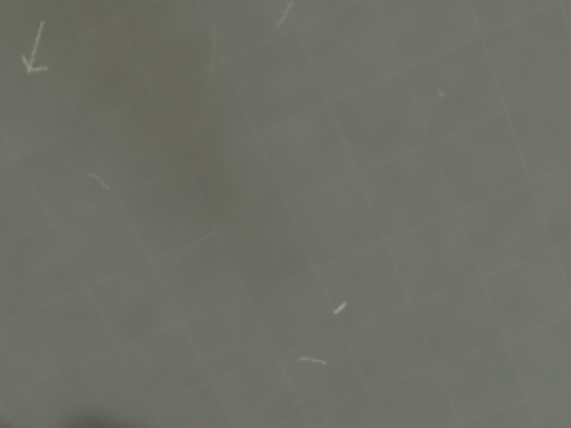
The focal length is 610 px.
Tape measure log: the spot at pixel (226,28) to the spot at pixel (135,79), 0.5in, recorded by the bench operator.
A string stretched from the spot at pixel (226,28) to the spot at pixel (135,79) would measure 0.5in.
